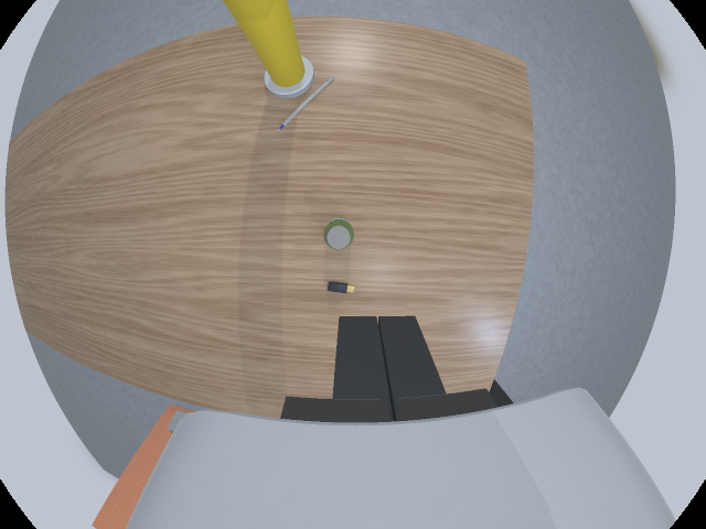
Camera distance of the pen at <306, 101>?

About 380 mm

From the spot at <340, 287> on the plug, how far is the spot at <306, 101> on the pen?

About 338 mm

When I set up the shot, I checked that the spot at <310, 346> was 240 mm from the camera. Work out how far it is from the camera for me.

240 mm

